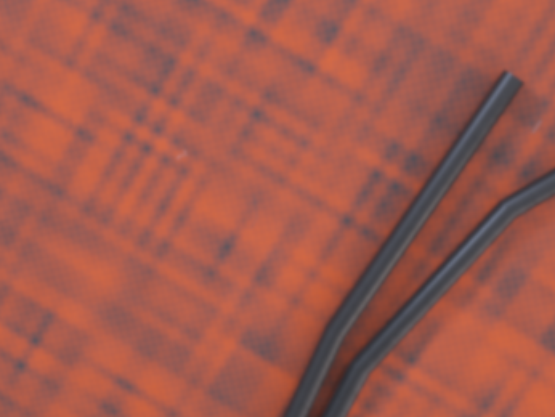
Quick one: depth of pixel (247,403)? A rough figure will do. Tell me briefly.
About 15 centimeters from the camera.
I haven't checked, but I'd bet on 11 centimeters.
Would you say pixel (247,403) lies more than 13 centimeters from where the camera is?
yes
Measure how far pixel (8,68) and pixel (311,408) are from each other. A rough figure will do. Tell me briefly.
About 8 centimeters.
